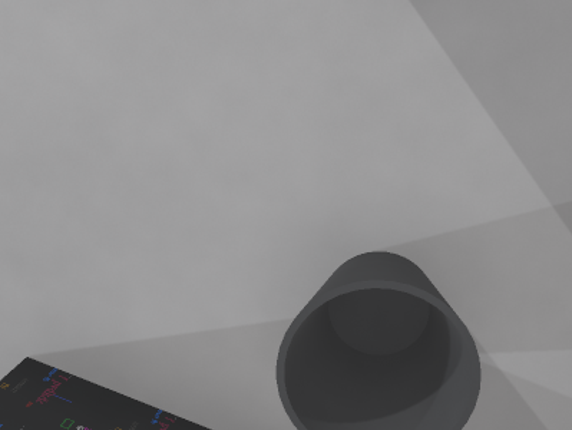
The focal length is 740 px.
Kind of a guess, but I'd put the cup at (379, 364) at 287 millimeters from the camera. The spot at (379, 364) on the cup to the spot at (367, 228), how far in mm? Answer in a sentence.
I'd say 62 millimeters.

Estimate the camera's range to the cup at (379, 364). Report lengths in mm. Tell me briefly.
333 millimeters.

